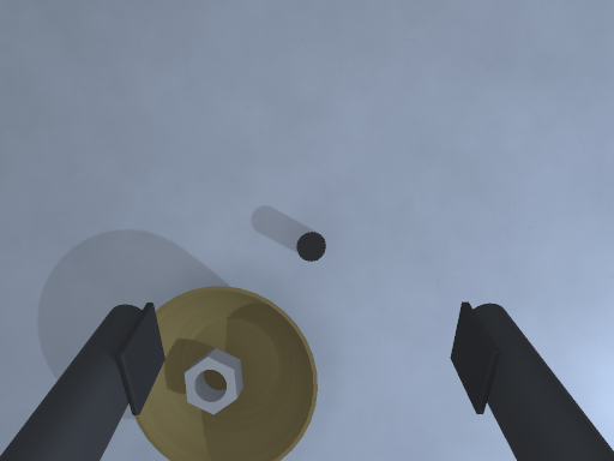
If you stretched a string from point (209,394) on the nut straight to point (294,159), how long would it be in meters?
They're about 0.197 metres apart.
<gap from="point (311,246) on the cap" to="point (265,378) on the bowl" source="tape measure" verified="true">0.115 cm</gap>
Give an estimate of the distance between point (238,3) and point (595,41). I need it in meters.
I get 0.275 metres.
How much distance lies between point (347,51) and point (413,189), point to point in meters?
That's roughly 0.12 metres.
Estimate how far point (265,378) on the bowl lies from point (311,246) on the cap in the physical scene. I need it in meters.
0.115 cm can't be right. It looks like about 0.115 metres.
